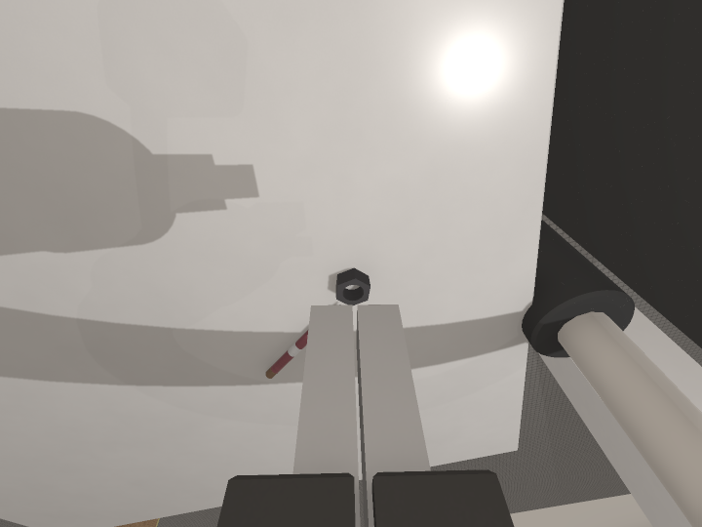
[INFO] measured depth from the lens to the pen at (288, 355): 29.5 cm
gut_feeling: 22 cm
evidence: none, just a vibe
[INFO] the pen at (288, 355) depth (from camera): 29.5 cm
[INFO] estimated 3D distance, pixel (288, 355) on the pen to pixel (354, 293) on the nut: 9.6 cm
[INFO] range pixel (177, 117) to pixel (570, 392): 171.5 cm
